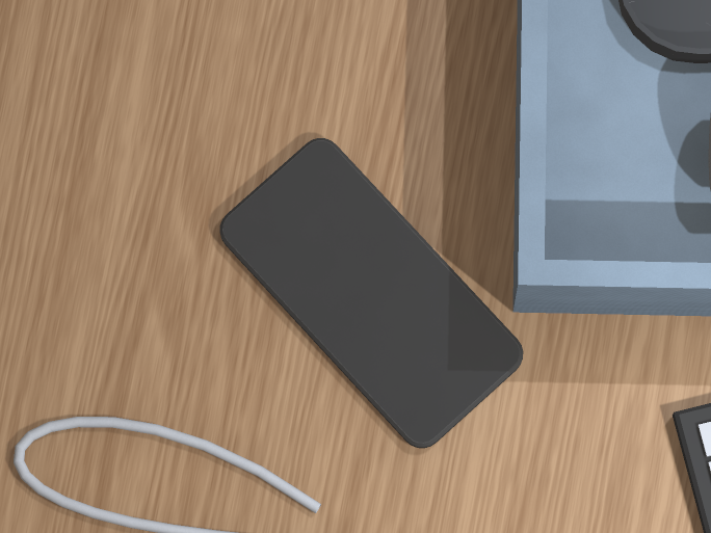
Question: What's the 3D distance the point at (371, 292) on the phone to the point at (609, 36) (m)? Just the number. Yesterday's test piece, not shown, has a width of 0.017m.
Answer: 0.18

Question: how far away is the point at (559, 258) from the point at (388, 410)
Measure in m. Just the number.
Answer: 0.11

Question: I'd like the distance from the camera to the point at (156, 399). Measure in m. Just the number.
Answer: 1.79

